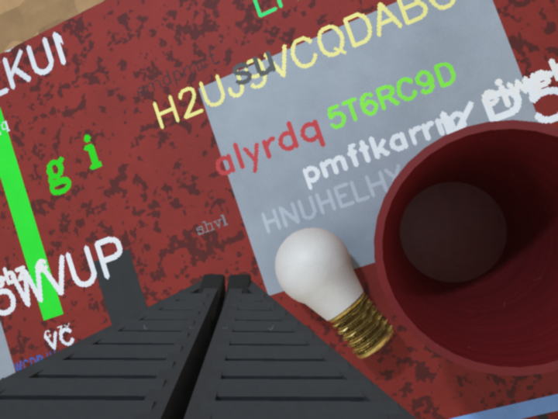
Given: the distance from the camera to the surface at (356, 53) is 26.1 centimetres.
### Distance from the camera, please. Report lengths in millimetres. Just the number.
261

